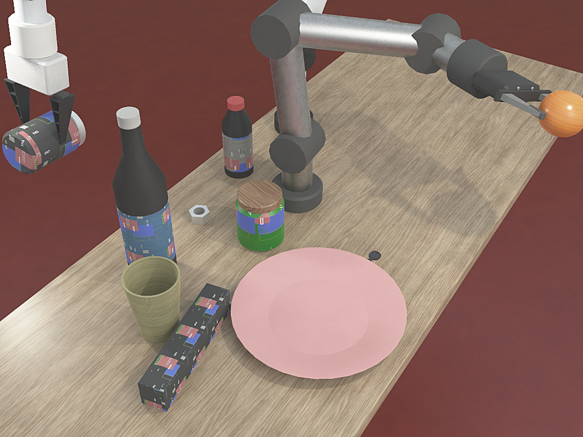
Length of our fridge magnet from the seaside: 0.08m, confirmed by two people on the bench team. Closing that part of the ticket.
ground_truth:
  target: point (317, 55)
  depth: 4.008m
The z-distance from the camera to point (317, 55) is 4.008m.
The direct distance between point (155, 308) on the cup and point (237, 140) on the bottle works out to 0.542m.
